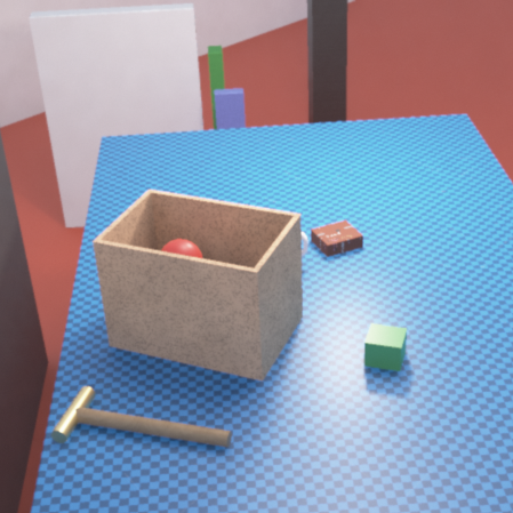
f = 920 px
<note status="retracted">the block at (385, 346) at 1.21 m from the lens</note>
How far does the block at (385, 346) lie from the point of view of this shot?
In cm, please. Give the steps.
True size: about 6.9 cm
Opposite edges: (364, 344), (405, 350)
Size in the image = sqrt((405 - 364)^2 + (350 - 344)^2) = 41 px
Distance from the camera = focal length * true size / size in the image = 920 * 6.9 / 41 = 154.8 cm
